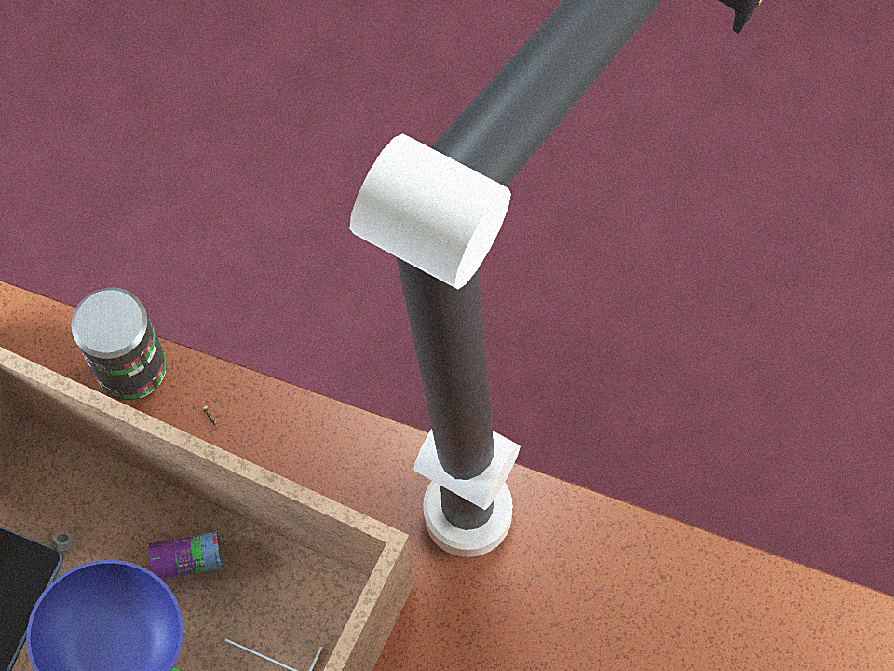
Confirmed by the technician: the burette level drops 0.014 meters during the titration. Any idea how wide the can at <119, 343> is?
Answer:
Around 0.06 meters, I'd say.
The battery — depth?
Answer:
Close to 1.71 meters.
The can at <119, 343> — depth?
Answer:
1.69 meters or so.
